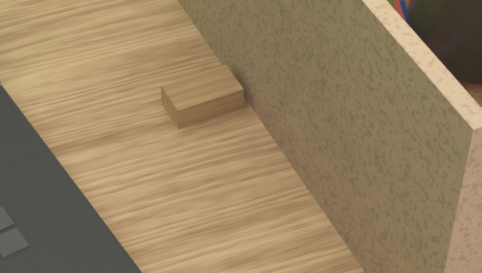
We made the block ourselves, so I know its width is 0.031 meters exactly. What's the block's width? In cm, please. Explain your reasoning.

Actual size ~ 3.1 cm (given)
No estimate is needed, so the answer is 3.1 cm.
